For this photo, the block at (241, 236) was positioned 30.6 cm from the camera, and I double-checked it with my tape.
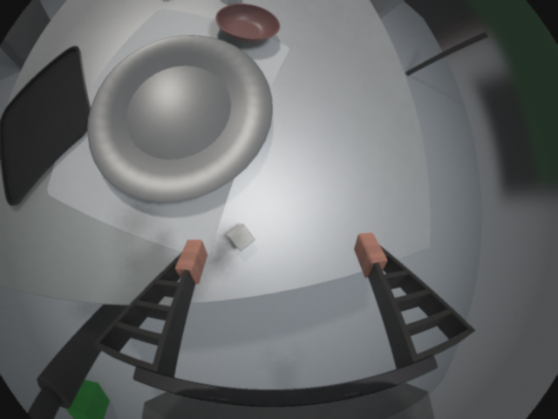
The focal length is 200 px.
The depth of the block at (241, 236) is 30.6 cm.
